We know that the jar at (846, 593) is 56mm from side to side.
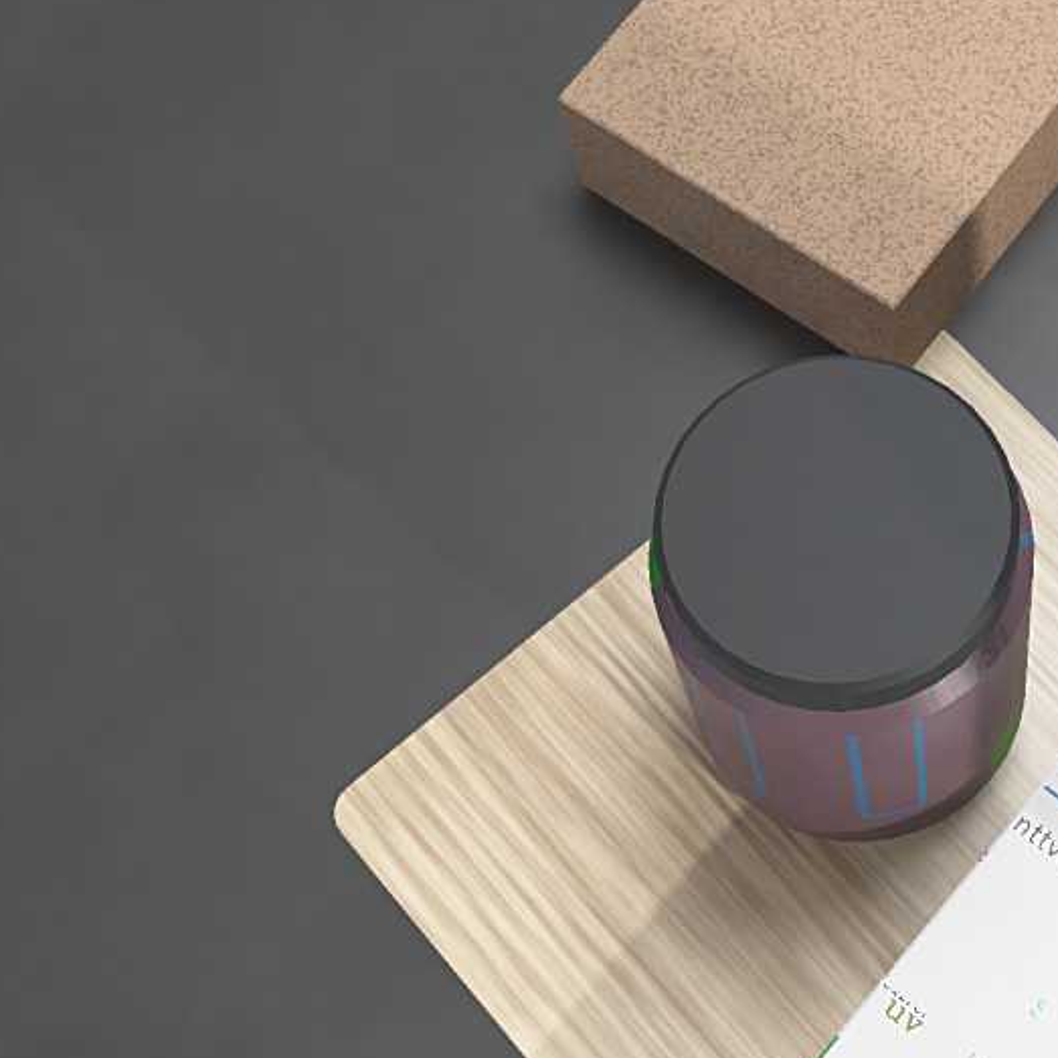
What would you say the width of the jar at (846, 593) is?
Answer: 56mm
